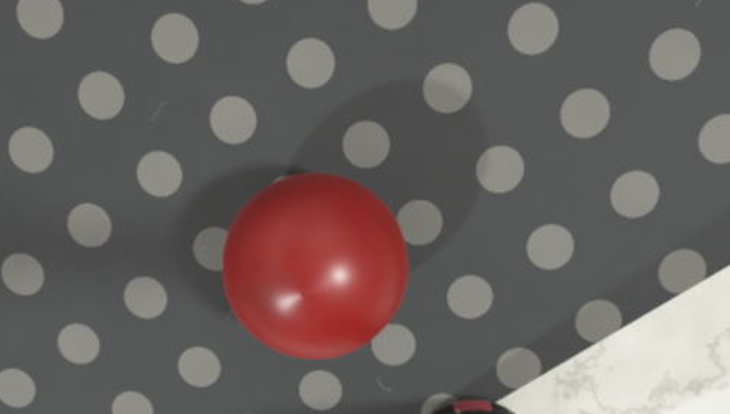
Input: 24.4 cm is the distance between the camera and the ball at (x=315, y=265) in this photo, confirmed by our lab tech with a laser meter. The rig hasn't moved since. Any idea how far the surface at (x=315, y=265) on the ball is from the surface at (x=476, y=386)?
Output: 13.1 cm
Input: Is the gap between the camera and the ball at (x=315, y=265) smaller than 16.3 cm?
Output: no
